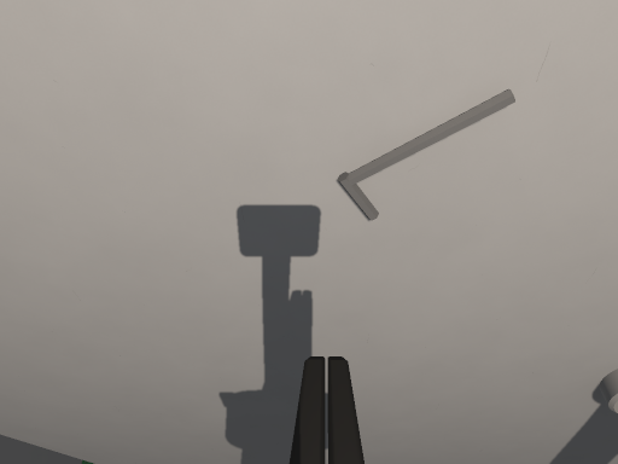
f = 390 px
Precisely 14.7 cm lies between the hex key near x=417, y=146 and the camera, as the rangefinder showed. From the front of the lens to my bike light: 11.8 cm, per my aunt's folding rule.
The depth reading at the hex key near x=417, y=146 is 14.7 cm.
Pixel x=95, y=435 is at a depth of 41.7 cm.
